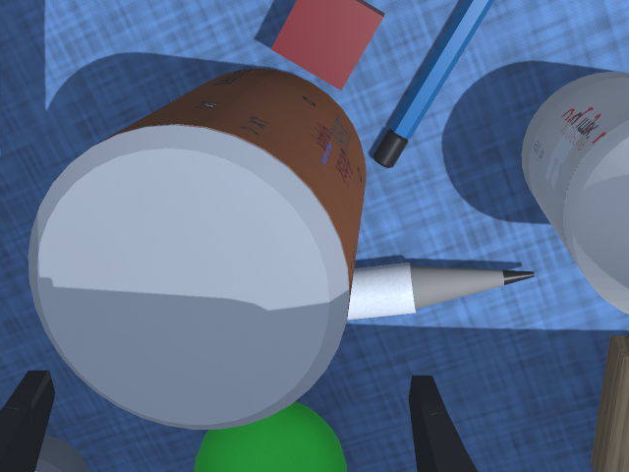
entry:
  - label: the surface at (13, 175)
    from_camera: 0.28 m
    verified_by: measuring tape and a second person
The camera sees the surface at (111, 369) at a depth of 0.172 m.
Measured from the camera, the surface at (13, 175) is 0.28 m away.
